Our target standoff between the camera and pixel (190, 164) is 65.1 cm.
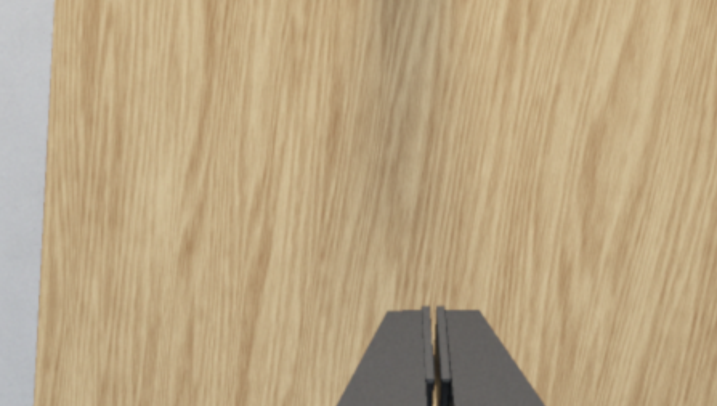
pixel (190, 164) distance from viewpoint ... 55 cm.
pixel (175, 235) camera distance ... 56.2 cm.
